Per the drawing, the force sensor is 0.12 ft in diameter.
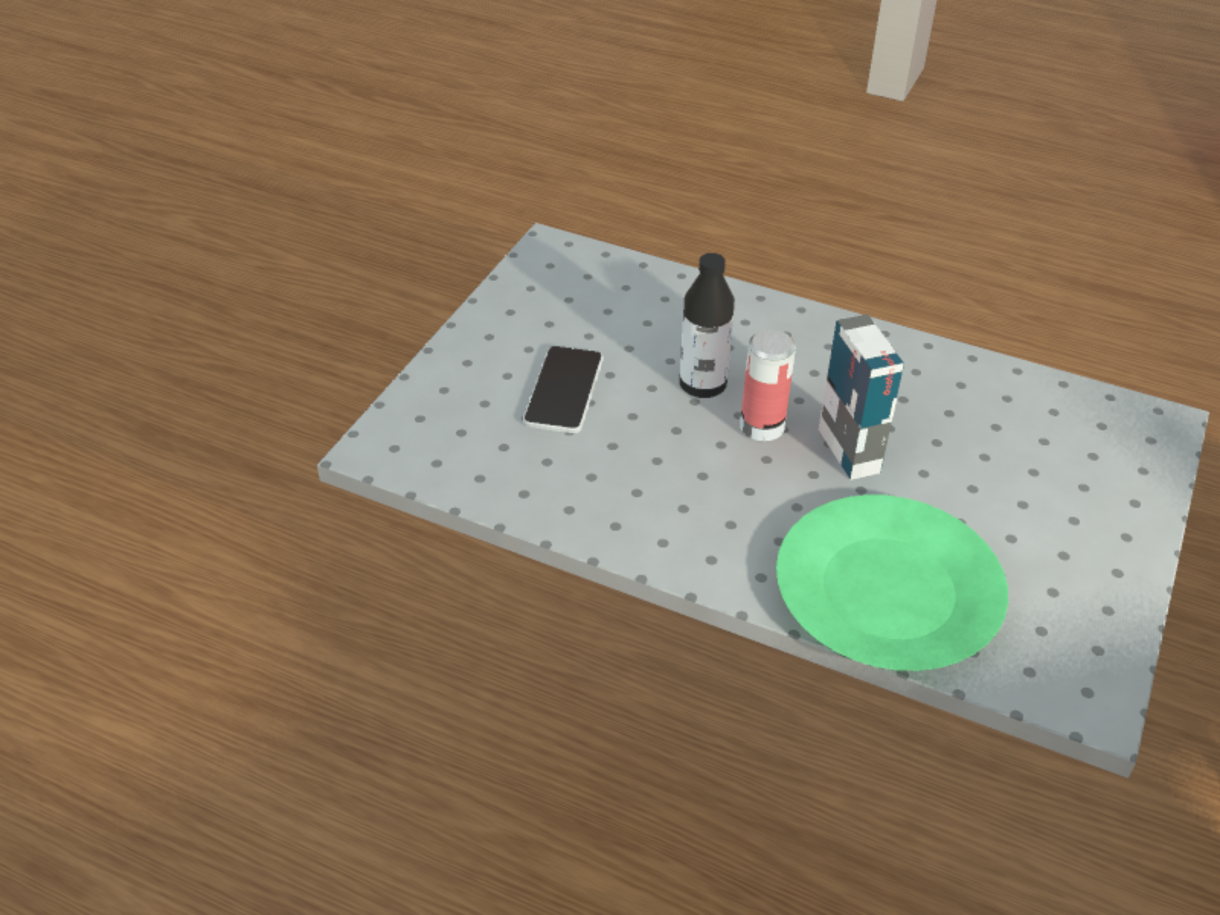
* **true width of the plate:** 0.8 ft
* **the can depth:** 4.9 ft
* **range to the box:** 4.7 ft
